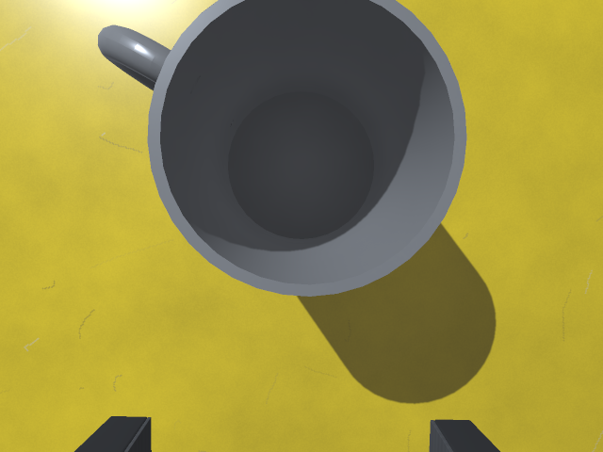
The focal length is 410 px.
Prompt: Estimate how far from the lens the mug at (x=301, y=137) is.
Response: About 197 mm.

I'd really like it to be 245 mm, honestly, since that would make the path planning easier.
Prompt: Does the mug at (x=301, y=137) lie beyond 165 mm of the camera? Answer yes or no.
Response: yes

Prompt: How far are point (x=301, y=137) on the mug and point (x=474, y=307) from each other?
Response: Roughly 124 mm.

